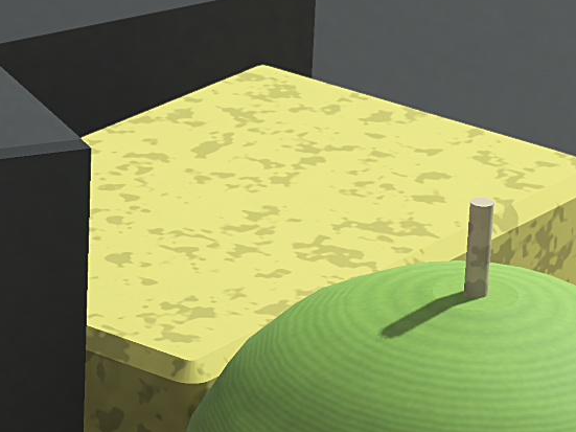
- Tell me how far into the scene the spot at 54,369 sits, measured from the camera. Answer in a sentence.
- That's 0.407 m.
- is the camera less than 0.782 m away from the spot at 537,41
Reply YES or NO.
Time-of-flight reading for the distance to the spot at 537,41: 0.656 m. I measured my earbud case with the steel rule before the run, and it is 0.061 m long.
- YES
